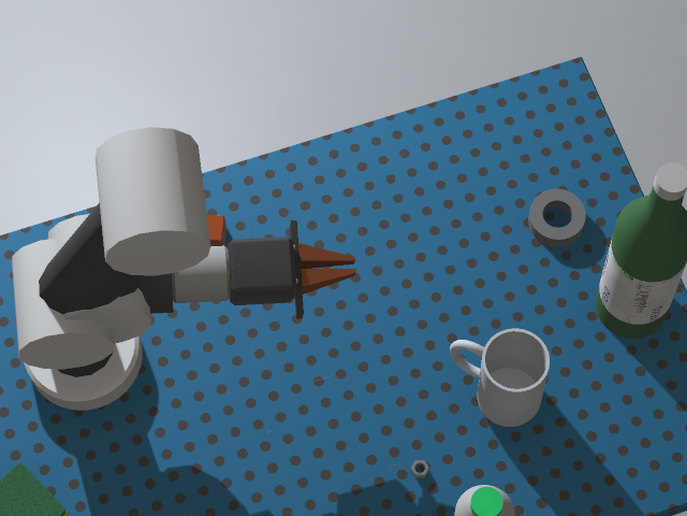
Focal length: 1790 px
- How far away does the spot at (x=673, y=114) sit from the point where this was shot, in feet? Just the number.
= 9.4
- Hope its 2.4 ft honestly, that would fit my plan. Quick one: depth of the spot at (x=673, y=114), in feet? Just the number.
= 9.4
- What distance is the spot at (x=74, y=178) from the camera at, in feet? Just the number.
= 9.3
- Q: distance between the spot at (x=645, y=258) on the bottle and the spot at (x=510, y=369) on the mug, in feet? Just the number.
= 0.7
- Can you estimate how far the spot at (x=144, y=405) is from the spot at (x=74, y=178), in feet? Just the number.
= 3.5
